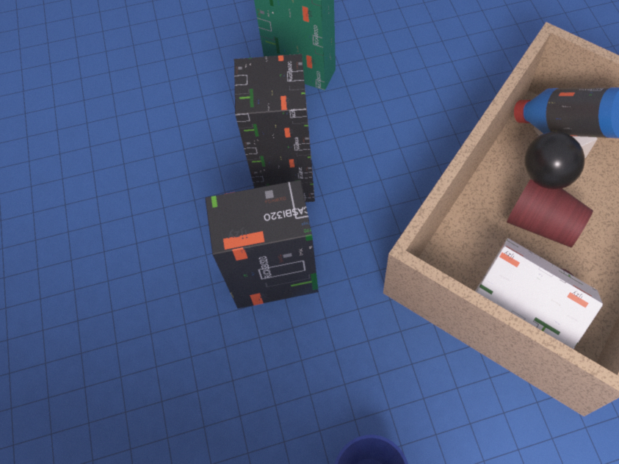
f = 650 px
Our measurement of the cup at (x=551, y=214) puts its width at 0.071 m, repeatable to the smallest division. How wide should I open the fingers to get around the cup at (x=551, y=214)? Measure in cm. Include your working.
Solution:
Real size = 7.1 cm (from the question)
Answer: 7.1 cm
